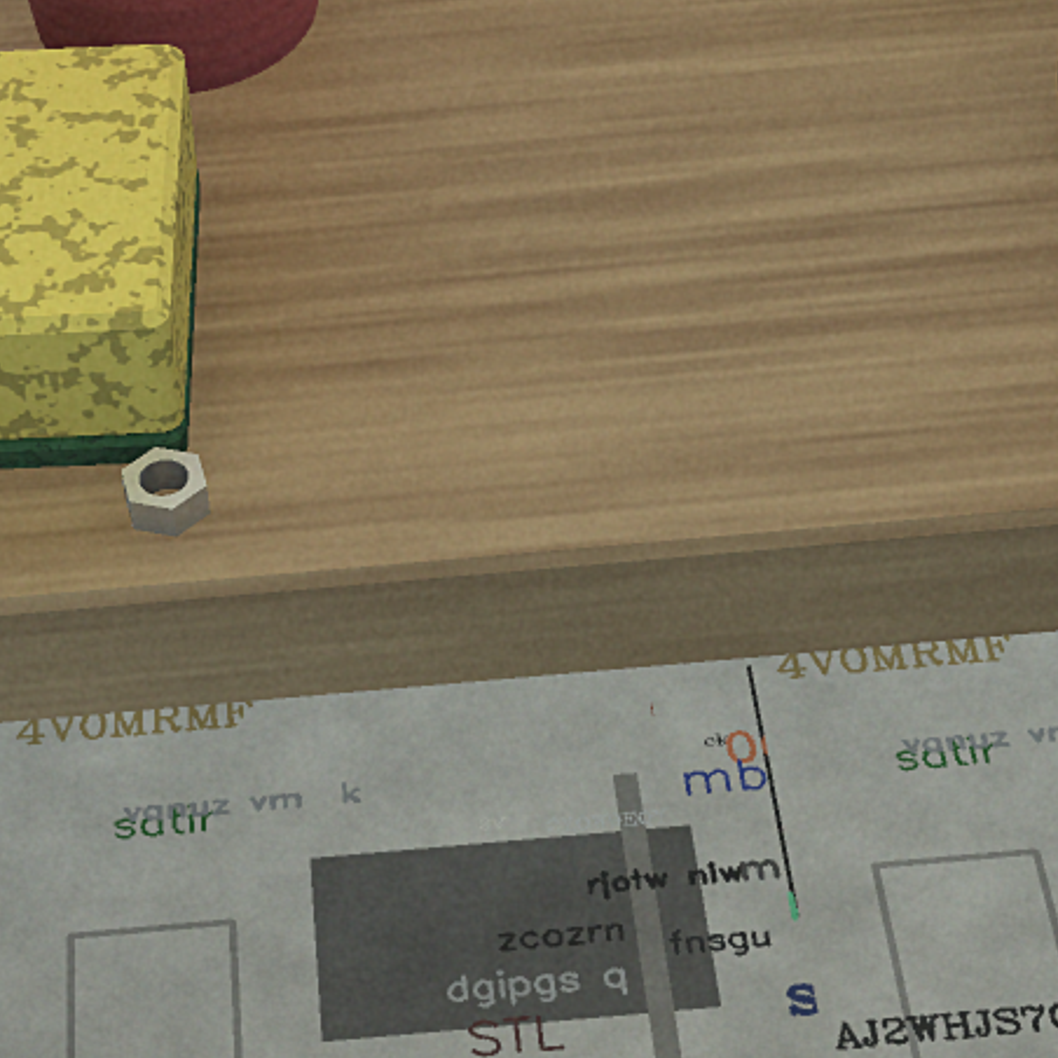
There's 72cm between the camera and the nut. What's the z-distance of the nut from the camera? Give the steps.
Depth = 72.0 cm (your figure)
There's nothing to calculate: the depth is 72.0 cm.
